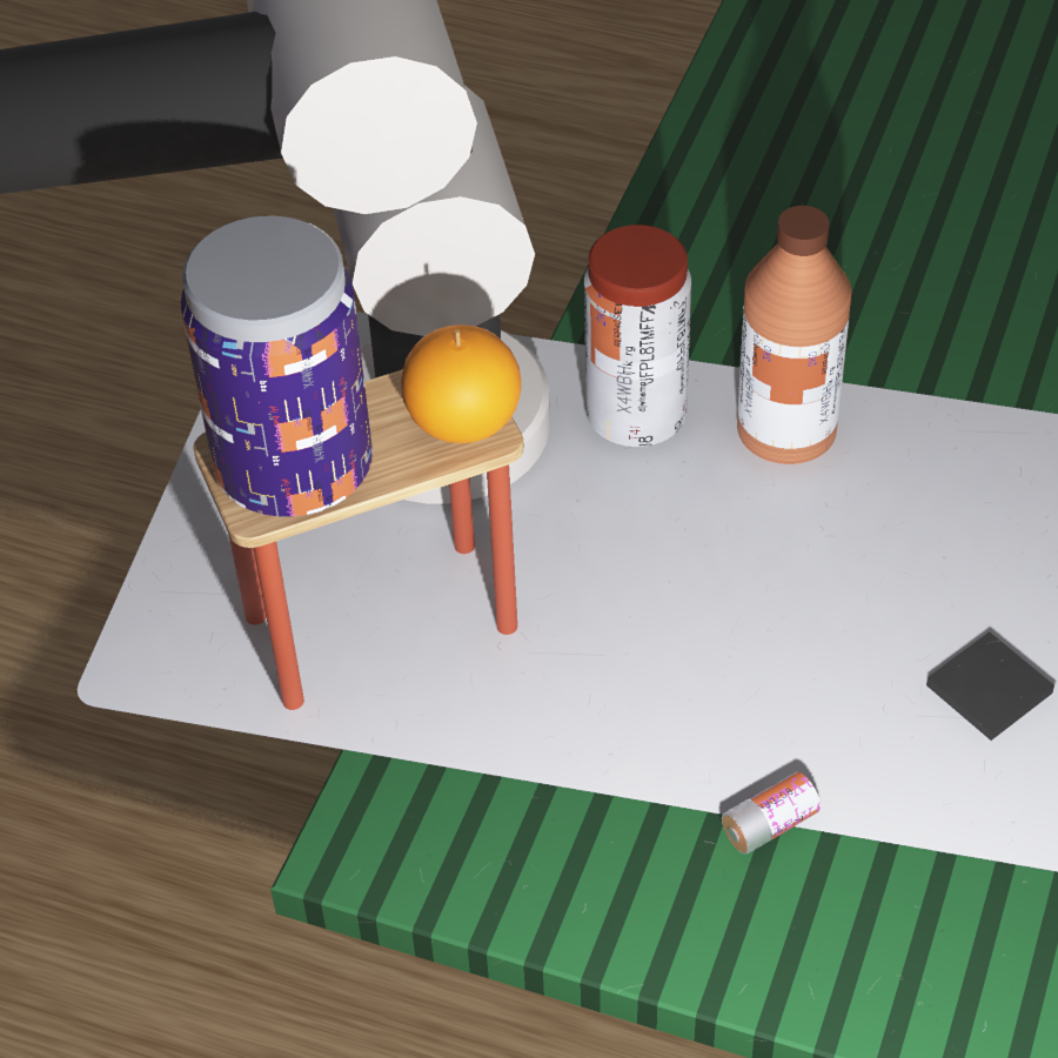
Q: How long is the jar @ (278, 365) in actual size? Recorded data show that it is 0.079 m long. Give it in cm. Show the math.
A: Actual size = 7.9 cm, as given
Answer: 7.9 cm
